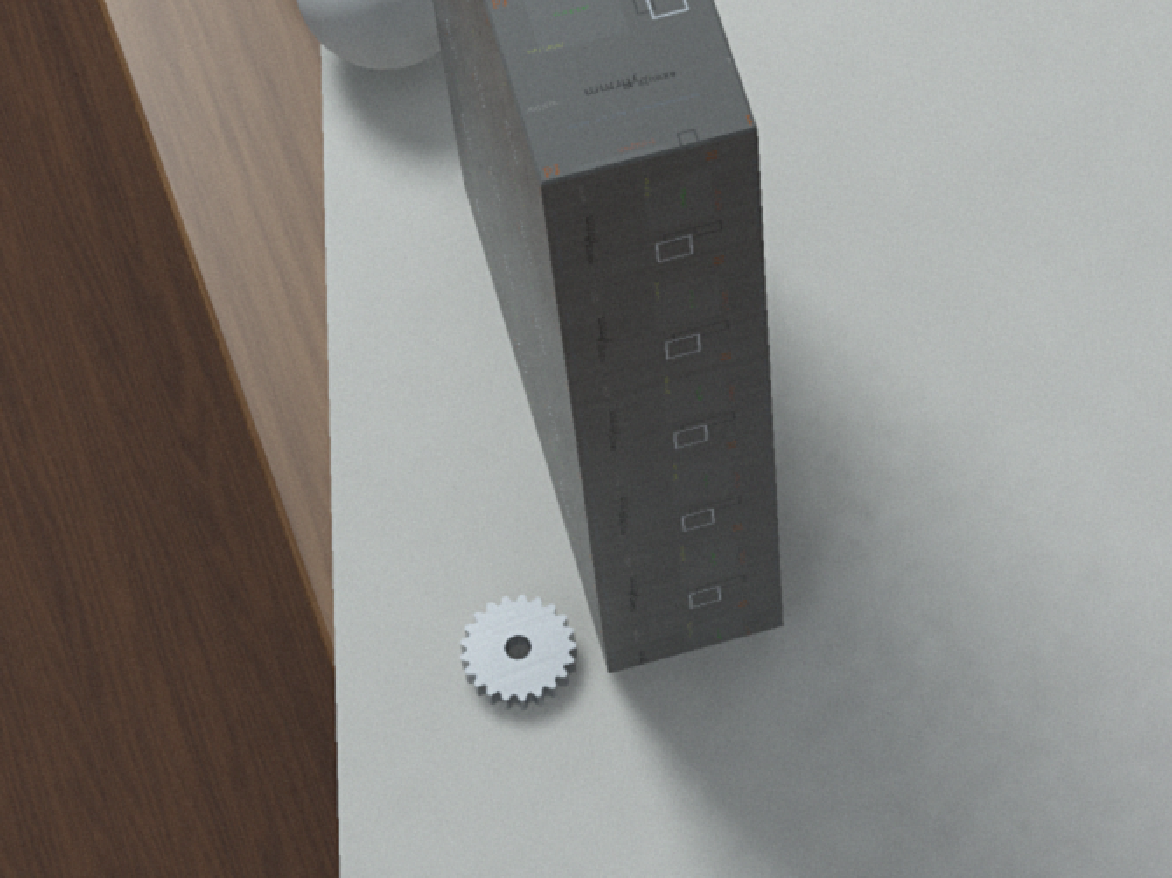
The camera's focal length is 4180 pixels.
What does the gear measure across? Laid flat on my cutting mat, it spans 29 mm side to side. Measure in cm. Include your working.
Physical size ≈ 2.9 cm (from the question)
Answer: 2.9 cm
